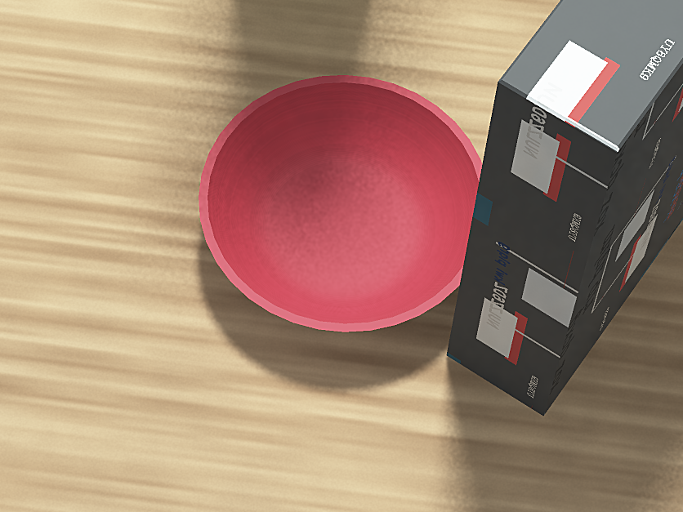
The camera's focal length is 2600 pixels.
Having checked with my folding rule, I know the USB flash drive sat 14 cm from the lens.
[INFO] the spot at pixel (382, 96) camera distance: 89.3 cm.
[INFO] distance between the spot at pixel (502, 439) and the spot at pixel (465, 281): 6.7 cm.
